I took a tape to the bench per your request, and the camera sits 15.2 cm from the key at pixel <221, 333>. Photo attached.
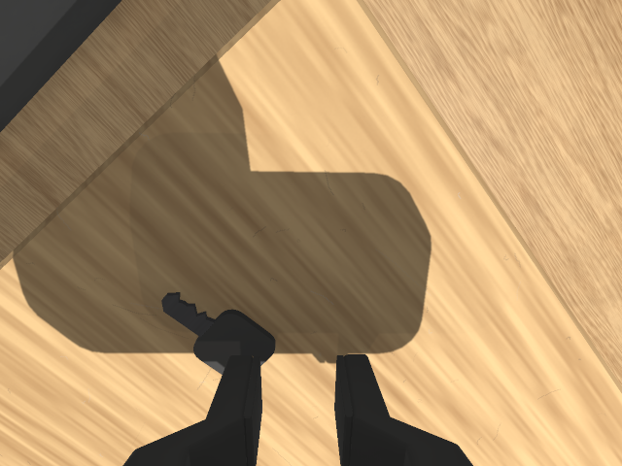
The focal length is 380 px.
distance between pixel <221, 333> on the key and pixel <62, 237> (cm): 6.9
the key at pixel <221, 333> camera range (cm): 15.2
